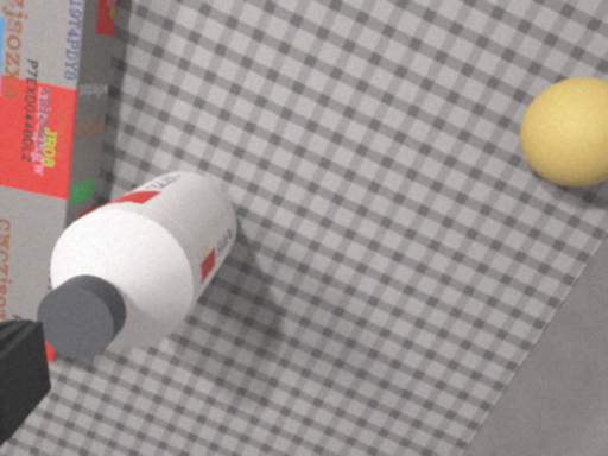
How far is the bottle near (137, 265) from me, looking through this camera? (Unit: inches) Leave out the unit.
9.2

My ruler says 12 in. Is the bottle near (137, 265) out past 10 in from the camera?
Yes

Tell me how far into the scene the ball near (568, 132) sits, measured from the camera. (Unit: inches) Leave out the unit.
14

